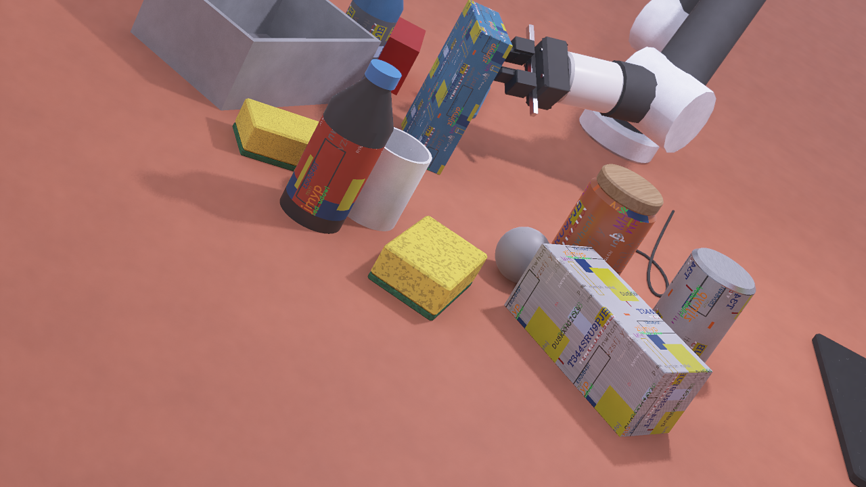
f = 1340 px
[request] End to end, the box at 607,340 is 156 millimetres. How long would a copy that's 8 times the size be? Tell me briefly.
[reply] Going by the figure you gave, it's 1248 millimetres.
